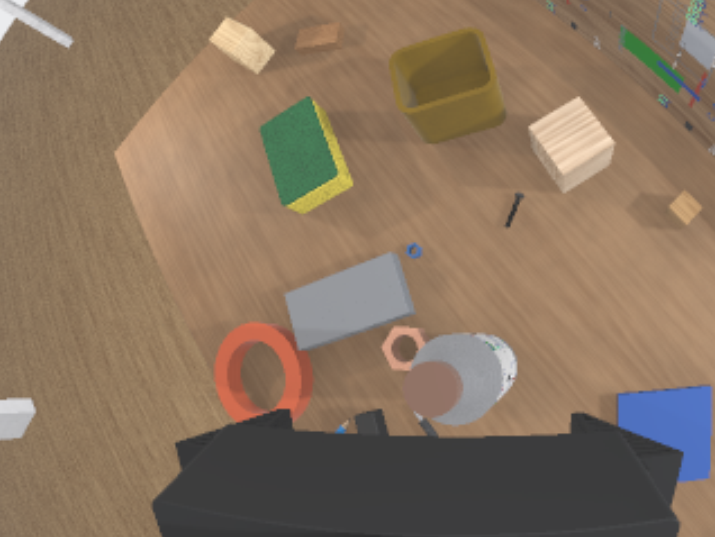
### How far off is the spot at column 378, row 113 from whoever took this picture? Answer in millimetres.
484

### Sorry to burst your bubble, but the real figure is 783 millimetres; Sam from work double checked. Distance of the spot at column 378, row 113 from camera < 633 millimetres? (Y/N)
N

